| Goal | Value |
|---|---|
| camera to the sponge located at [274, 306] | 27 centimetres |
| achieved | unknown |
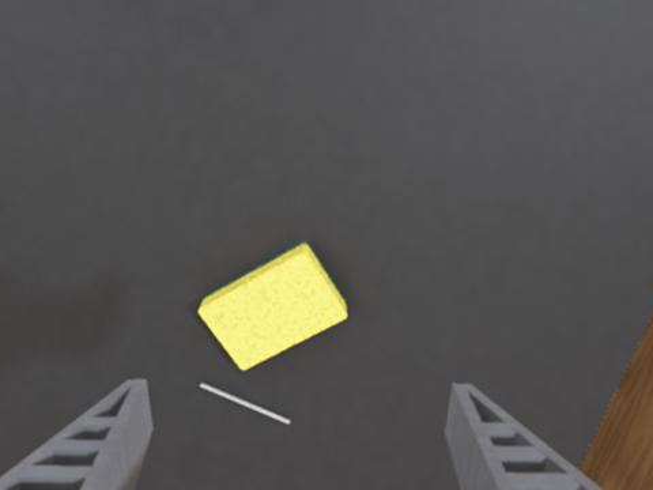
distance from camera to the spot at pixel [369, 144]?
Approx. 39.7 centimetres.
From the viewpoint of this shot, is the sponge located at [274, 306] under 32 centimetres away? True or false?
False.
